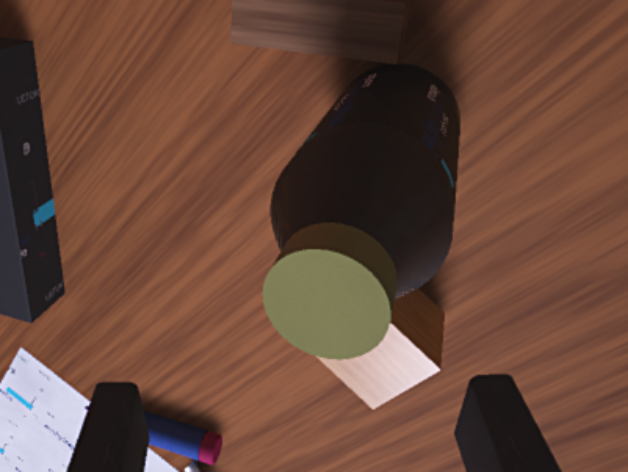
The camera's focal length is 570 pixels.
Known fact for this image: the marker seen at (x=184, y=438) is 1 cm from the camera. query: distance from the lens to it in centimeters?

That 1 cm doesn't fit this picture. I'd estimate 36.6 cm.

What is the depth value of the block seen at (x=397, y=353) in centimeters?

25.7 cm

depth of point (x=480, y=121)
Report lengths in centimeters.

24.1 cm

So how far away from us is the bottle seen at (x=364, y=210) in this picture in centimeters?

14.2 cm

